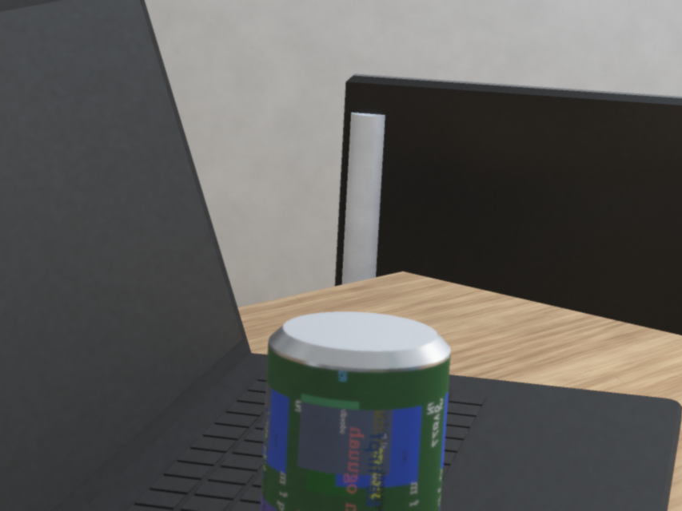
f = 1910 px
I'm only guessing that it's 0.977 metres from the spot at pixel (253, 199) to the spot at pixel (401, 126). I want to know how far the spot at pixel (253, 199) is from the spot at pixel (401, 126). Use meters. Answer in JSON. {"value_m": 1.131}
